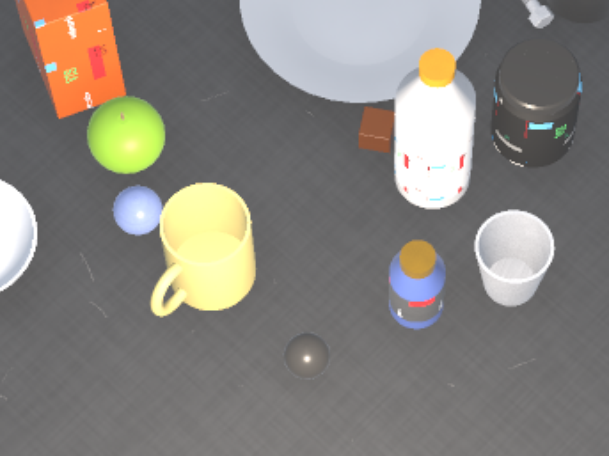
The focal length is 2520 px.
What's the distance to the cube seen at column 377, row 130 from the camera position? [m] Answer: That's 2.22 m.
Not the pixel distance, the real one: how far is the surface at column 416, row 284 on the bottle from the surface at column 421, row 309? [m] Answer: The distance is about 0.04 m.
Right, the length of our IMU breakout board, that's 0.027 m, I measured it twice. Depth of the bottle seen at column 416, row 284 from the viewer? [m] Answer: The camera is 2.09 m from the bottle seen at column 416, row 284.
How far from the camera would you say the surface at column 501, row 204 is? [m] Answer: The surface at column 501, row 204 sits about 2.21 m away.
